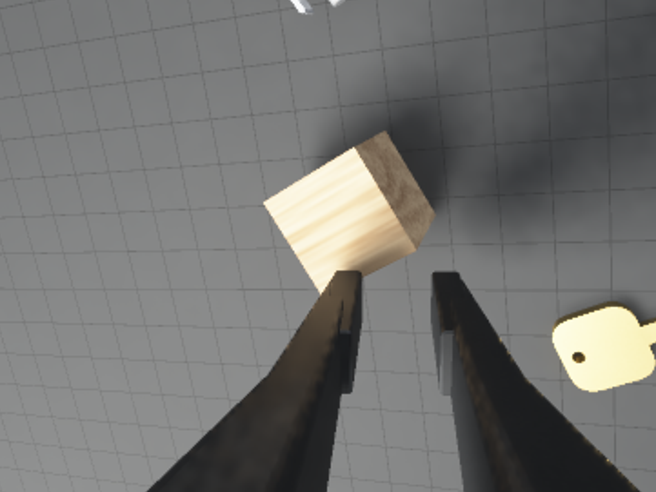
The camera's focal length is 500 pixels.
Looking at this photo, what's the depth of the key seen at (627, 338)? 13.9cm
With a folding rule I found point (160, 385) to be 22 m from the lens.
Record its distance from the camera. About 22cm, going by the photo. Is 22 m a typo?
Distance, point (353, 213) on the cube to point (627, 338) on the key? 8.9cm
